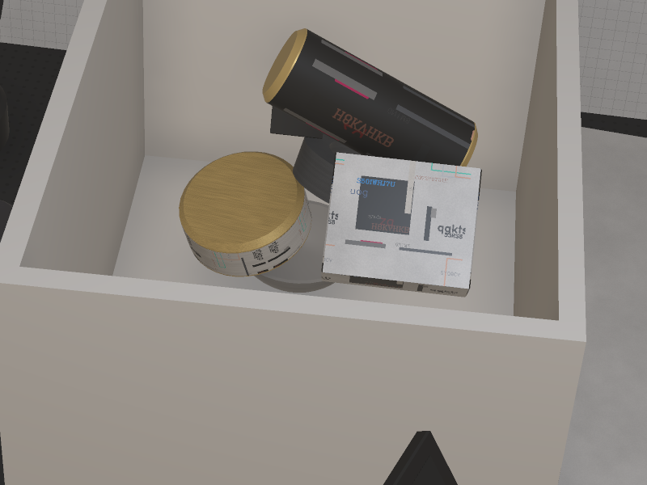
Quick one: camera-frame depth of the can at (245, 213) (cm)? 121.5 cm
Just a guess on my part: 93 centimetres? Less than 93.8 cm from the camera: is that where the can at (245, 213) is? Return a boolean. false
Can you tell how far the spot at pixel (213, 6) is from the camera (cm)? 127.1 cm
